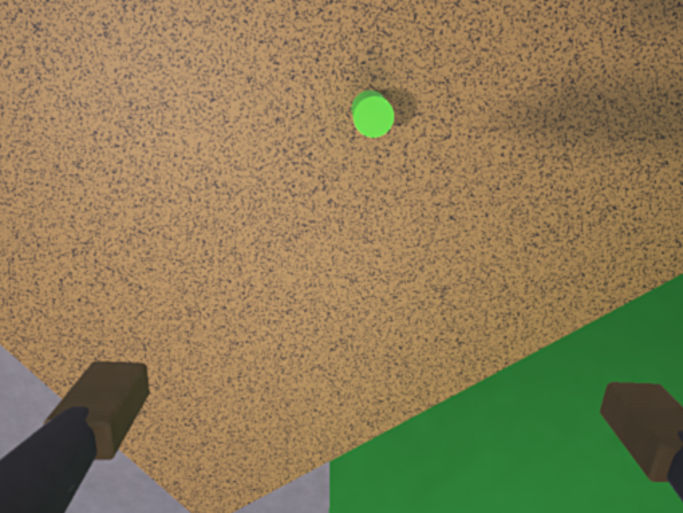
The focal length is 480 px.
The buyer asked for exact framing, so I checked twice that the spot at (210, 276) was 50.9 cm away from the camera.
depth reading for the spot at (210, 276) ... 50.9 cm
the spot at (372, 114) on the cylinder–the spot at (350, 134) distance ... 6.3 cm
